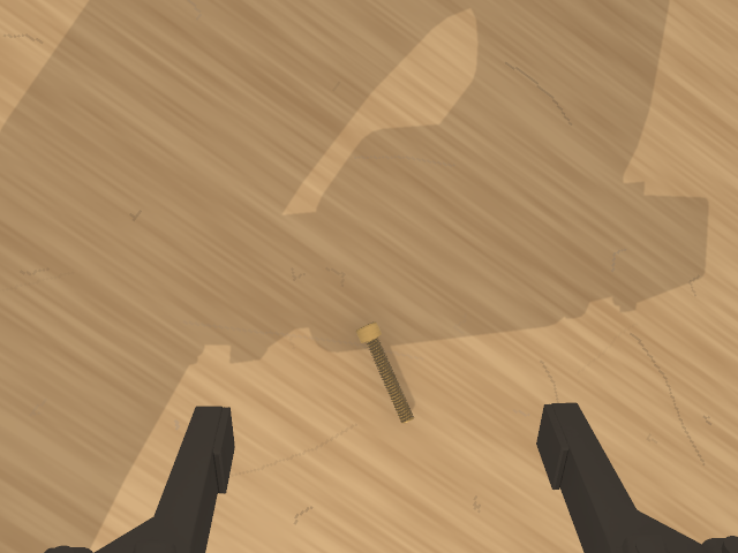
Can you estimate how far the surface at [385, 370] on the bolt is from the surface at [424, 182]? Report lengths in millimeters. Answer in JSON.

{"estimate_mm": 54}

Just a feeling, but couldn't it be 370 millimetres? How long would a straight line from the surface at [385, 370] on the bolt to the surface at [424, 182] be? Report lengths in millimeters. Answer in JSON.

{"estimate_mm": 54}

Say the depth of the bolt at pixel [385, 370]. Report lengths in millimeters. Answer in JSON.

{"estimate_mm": 174}

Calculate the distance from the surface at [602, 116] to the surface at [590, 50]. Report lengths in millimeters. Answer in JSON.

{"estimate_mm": 21}

